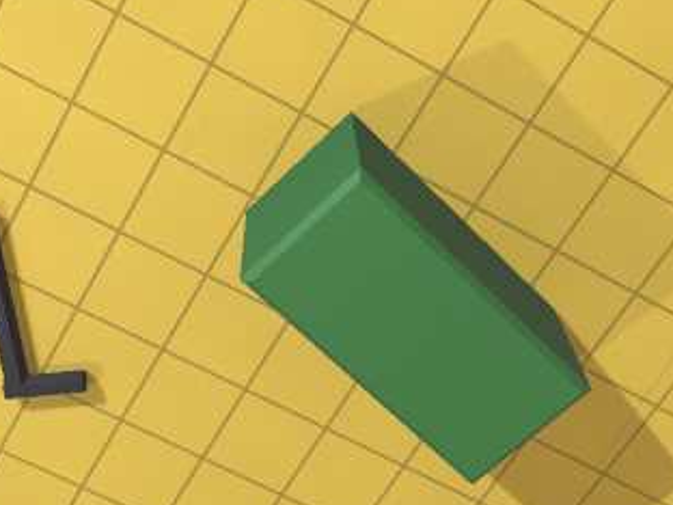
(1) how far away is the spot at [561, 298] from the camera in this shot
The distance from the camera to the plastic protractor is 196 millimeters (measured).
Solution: The camera is 249 millimeters from the spot at [561, 298].
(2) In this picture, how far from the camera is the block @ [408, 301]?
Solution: Close to 208 millimeters.
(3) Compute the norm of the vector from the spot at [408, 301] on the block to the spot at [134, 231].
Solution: Roughly 65 millimeters in a straight line.
